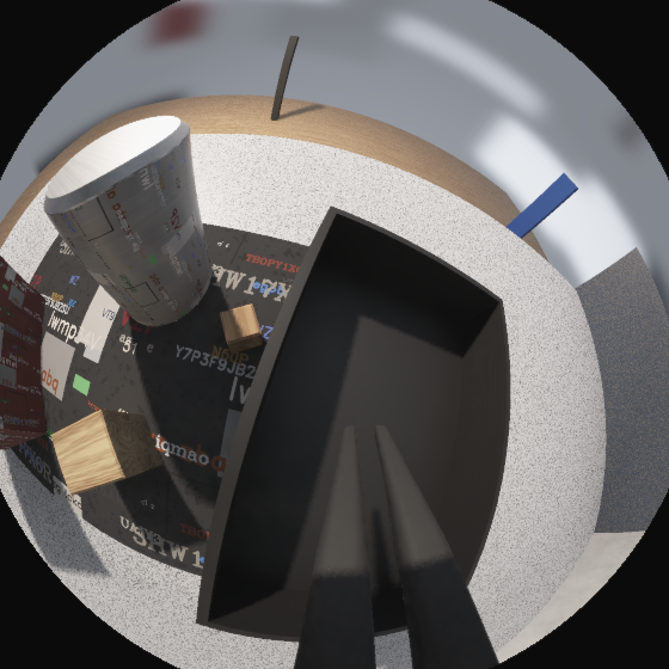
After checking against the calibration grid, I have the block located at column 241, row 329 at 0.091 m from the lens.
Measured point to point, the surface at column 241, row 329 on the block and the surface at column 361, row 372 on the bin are 0.061 m apart.
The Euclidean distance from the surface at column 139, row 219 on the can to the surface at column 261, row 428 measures 0.091 m.
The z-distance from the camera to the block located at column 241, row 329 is 0.091 m.
